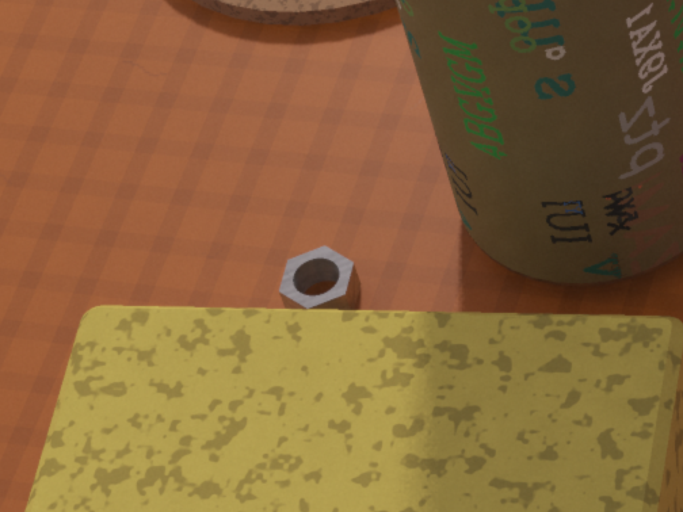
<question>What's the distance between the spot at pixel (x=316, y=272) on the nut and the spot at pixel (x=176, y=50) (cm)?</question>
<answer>Approximately 7.1 cm</answer>
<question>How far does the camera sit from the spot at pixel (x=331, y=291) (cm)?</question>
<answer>Approximately 63.3 cm</answer>
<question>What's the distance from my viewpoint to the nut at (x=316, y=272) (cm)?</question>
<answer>Approximately 64.2 cm</answer>
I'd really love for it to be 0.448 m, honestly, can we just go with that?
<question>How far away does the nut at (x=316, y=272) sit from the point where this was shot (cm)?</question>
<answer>Approximately 64.2 cm</answer>
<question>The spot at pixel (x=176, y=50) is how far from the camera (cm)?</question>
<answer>Approximately 69 cm</answer>
